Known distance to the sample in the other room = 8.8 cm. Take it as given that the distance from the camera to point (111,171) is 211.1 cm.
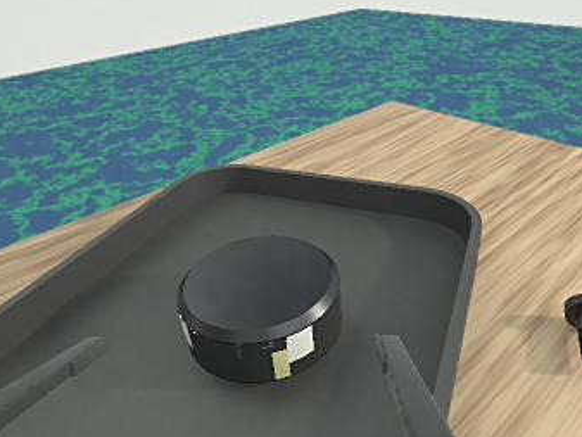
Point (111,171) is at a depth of 211.1 cm.
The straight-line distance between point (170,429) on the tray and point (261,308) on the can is 6.6 cm.
